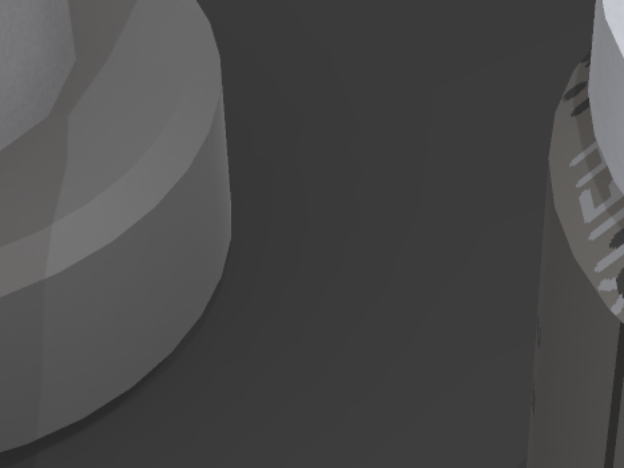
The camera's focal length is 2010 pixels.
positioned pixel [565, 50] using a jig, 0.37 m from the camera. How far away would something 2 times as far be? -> 0.74 m
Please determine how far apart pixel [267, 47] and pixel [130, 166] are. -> Roughly 0.089 m
